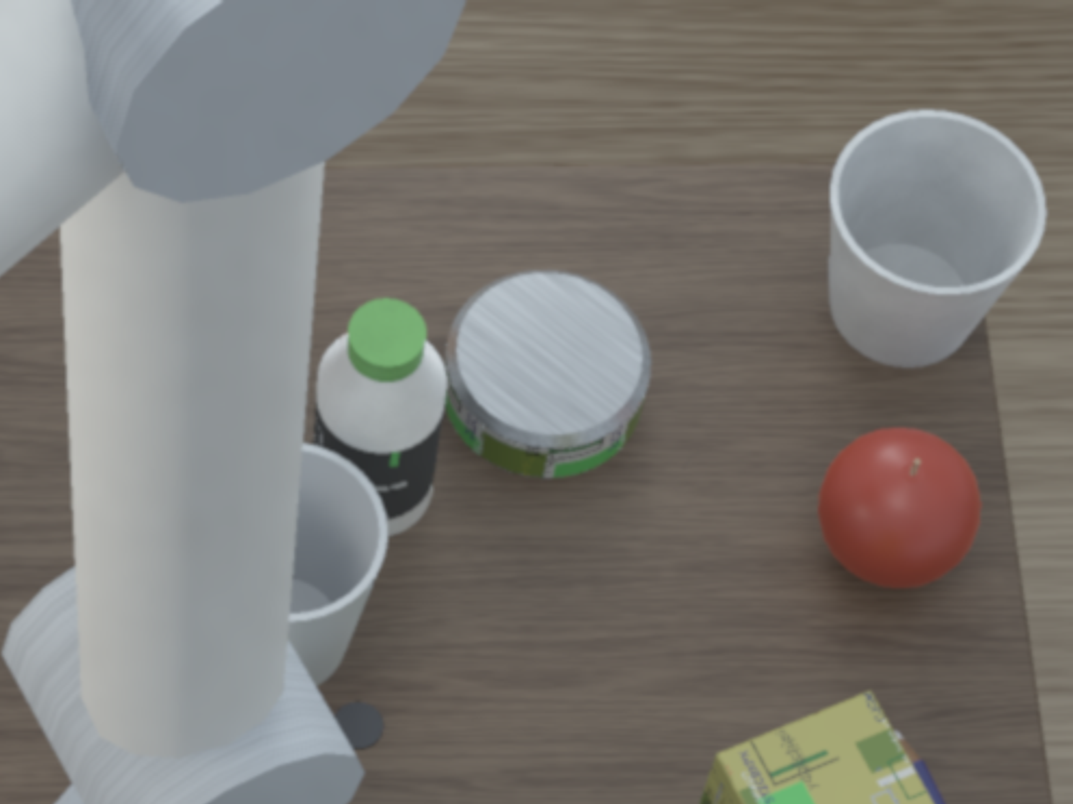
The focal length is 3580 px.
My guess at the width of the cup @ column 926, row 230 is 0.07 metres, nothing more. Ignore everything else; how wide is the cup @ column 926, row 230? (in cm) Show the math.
Distance from the camera ≈ 146.1 cm
Endpoints: (831, 238), (1039, 238)
Size in pixels = 1039 - 831 = 208 px
Physical size = distance from the camera * size in pixels / focal length = 146.1 * 208 / 3580 = 8.5 cm
